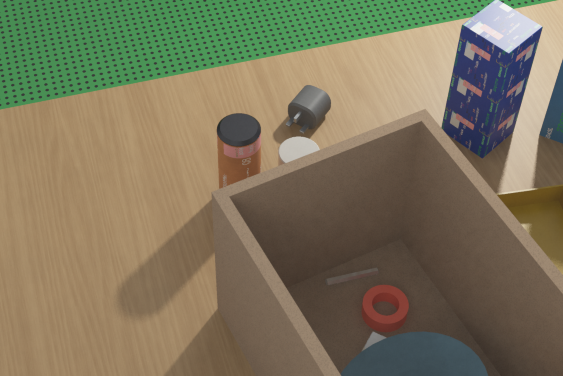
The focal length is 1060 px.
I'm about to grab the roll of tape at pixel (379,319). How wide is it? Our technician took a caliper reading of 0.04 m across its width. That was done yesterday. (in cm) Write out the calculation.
Actual size = 4.0 cm (as stated)
So the width is 4.0 cm.
